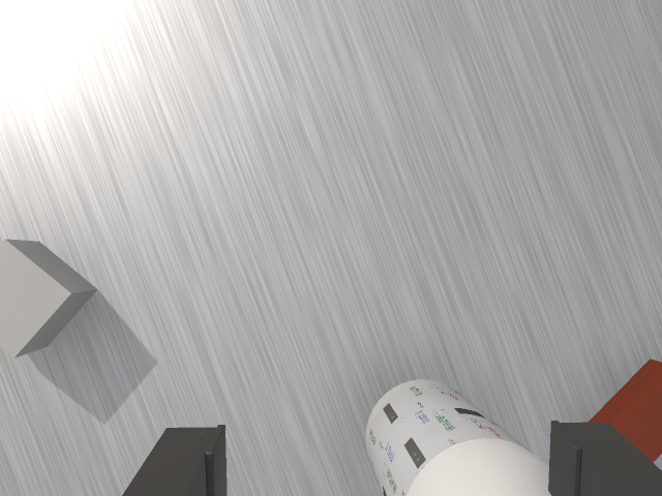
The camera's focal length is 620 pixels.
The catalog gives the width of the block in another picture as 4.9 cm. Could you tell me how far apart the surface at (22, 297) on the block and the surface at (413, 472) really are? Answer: About 20.5 cm.
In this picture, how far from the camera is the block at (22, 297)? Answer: About 31.1 cm.
